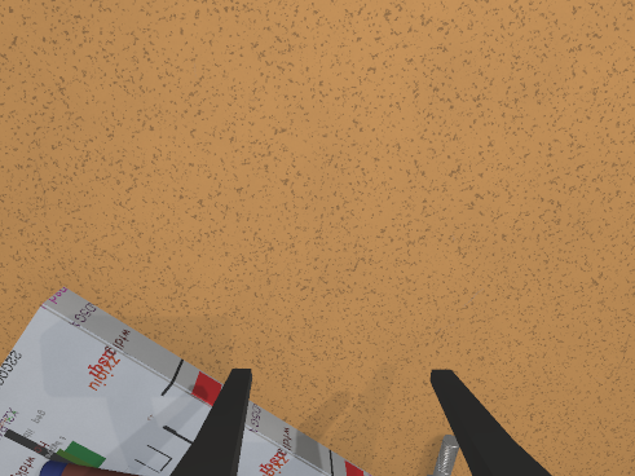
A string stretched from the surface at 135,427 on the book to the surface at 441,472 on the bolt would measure 0.15 meters.
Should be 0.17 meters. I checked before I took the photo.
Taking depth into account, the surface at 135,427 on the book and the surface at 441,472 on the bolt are 0.17 meters apart.
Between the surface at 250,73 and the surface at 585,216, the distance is 0.17 meters.
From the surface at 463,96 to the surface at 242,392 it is 0.15 meters.
